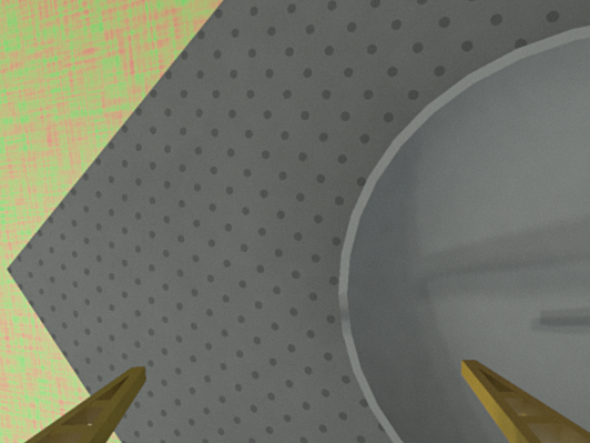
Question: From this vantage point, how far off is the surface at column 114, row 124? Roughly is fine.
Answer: ~20 cm

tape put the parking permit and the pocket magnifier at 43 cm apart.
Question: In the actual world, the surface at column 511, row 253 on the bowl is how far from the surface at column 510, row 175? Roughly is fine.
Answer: ~3 cm

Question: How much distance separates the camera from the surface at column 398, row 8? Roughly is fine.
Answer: ~15 cm

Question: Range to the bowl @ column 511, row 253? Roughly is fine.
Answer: ~14 cm

